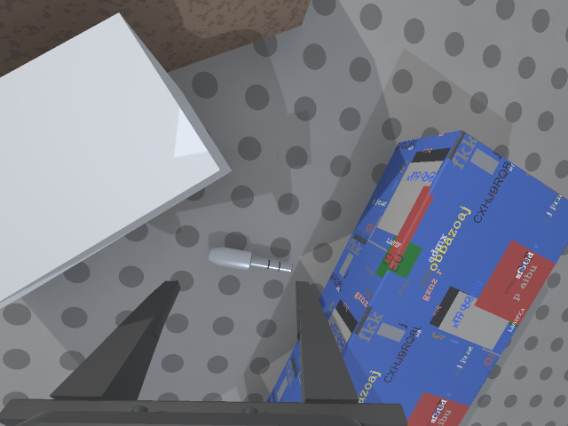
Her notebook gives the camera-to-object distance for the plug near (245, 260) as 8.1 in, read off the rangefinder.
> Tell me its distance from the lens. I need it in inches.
From what you told me, 8.1 in.
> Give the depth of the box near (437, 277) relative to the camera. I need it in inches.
Depth: 6.9 in.
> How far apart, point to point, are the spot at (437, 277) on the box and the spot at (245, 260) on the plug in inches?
It comes to 6 in.
